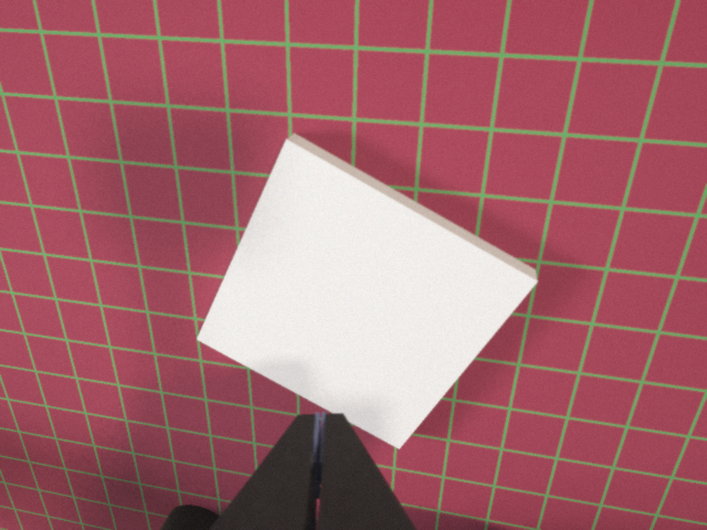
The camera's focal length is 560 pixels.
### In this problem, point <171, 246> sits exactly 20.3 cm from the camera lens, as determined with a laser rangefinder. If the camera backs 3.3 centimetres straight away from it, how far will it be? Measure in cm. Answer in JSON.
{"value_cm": 23.6}

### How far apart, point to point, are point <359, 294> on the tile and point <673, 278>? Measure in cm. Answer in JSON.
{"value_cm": 9.7}

